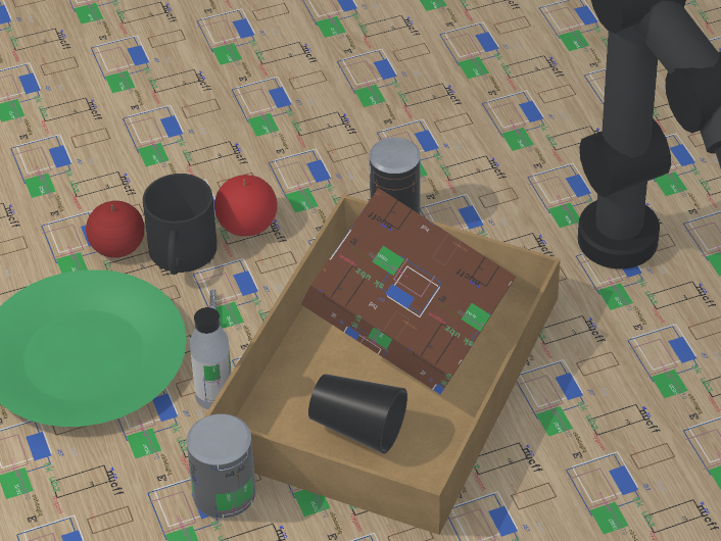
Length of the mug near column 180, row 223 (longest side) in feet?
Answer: The overall length of the mug near column 180, row 223 works out to 0.4 ft.
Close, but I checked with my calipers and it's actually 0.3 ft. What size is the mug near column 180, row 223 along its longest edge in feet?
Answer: Along its longest axis, the mug near column 180, row 223 measures 0.3 ft.
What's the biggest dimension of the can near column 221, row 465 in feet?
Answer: The overall length of the can near column 221, row 465 works out to 0.3 ft.
